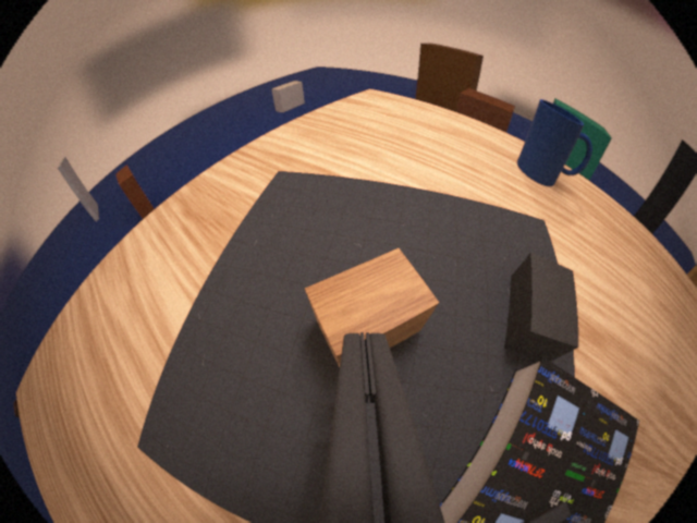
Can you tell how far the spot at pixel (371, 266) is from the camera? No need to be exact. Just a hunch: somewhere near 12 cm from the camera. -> Approx. 15 cm.
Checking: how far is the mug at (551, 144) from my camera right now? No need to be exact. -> Approx. 22 cm.
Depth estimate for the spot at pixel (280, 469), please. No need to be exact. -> Approx. 11 cm.
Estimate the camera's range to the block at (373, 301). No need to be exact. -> Approx. 13 cm.
